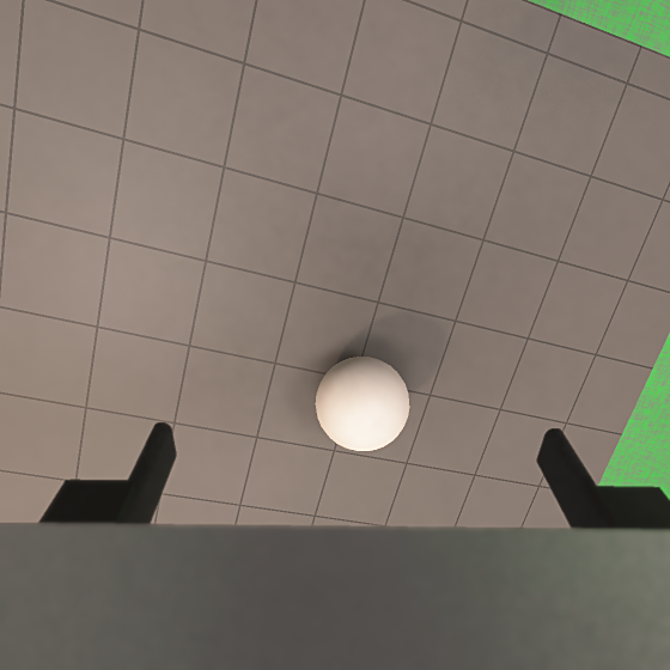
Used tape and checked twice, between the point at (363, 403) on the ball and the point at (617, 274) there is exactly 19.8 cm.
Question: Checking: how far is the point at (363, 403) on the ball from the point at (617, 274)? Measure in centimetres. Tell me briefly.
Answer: It's 19.8 cm.

